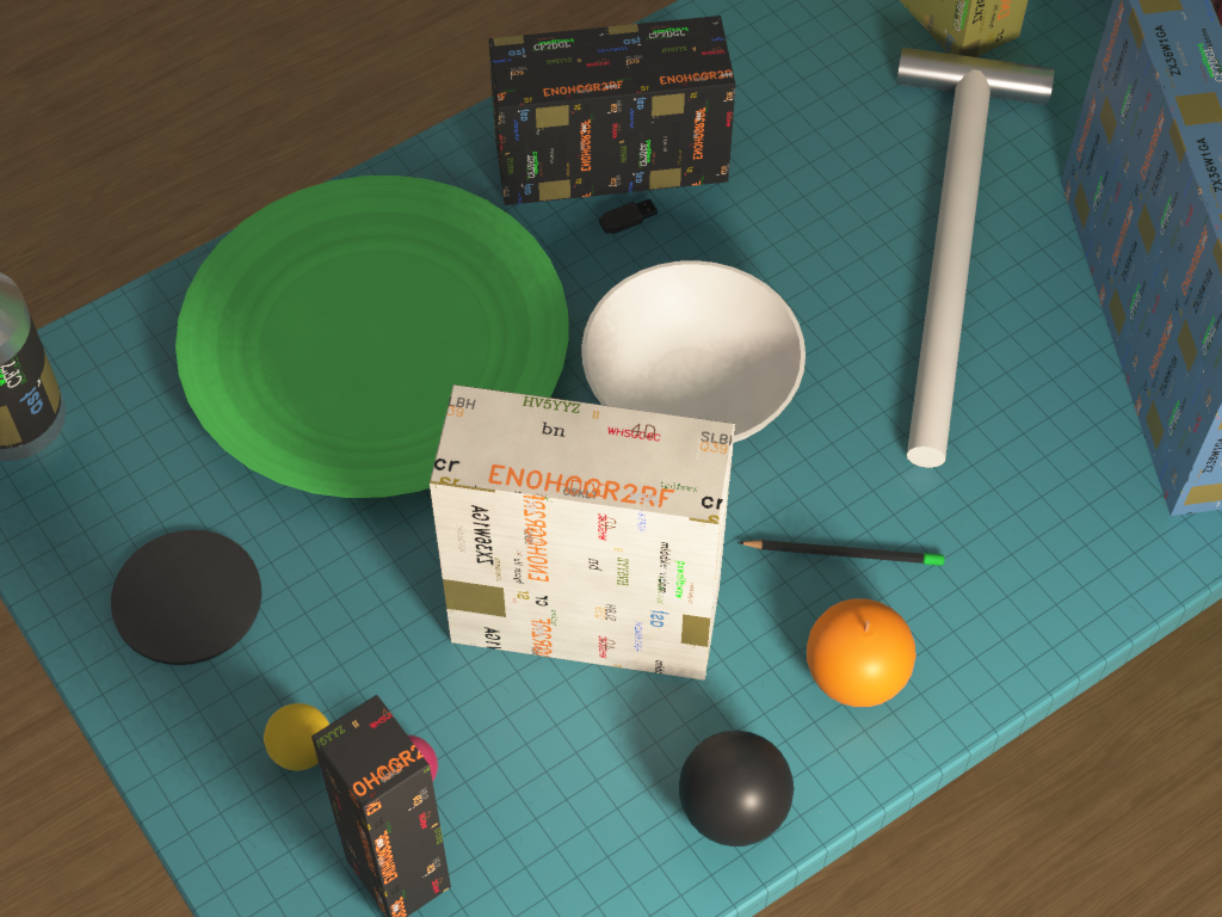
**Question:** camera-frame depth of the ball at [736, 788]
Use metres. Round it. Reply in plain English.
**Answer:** Estimated at 1.2 m.

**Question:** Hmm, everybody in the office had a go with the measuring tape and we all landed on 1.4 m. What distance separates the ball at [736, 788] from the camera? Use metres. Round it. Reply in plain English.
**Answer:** Using the given value, 1.4 m.

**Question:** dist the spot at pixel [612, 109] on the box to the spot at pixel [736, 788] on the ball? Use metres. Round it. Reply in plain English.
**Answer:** It comes to 0.6 m.

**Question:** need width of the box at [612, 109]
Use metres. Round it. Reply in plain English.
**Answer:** 0.2 m wide.

